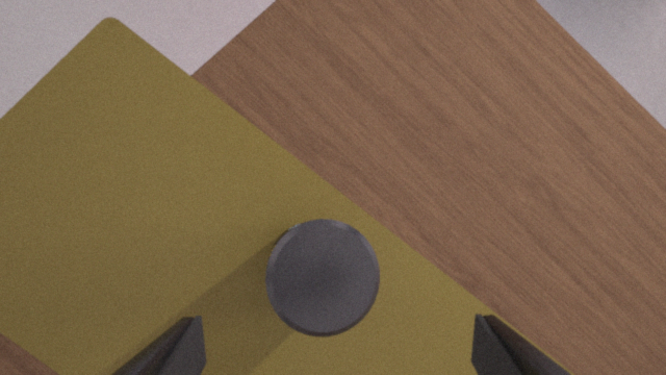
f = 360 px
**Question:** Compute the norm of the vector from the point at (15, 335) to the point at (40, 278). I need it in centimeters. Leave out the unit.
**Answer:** 4.7

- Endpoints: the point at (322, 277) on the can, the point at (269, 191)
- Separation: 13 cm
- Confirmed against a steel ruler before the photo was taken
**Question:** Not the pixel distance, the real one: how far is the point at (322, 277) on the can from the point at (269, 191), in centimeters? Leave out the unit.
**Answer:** 13

